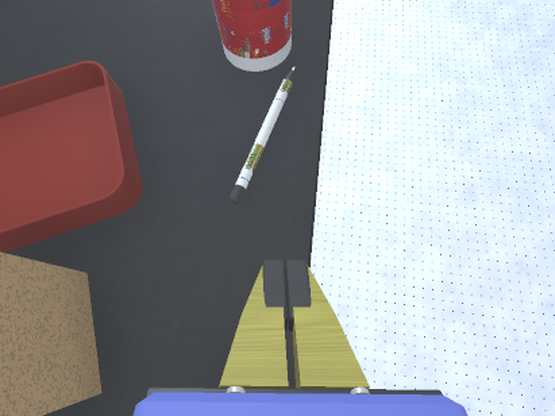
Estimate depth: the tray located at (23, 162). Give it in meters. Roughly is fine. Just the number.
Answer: 0.26
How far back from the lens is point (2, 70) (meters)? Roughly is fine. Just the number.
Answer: 0.29
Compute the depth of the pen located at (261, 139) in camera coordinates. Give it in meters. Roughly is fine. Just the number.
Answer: 0.25
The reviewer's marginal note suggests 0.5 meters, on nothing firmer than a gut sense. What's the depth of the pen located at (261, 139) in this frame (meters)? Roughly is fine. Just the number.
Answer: 0.25
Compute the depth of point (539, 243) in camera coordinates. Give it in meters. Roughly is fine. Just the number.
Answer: 0.87
